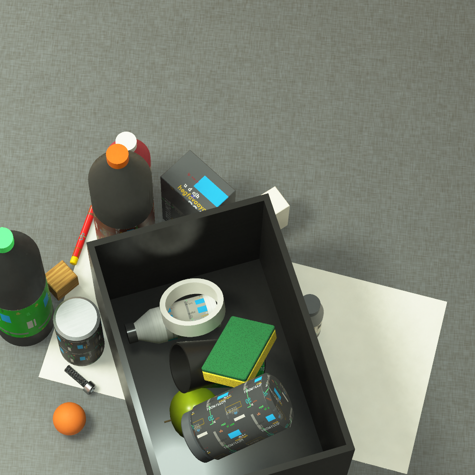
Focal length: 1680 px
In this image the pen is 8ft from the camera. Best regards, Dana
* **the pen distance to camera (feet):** 8
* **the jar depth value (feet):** 7
